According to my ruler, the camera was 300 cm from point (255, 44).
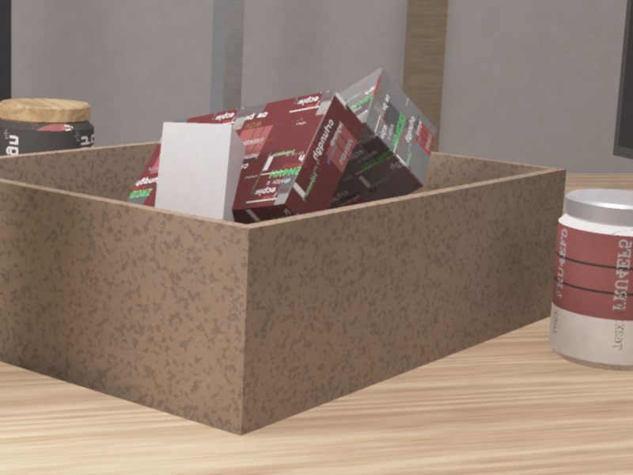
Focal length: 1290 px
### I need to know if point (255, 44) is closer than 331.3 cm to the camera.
Yep.

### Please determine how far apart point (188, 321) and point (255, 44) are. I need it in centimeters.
243.7 cm.

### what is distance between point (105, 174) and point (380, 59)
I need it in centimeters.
226.9 cm.

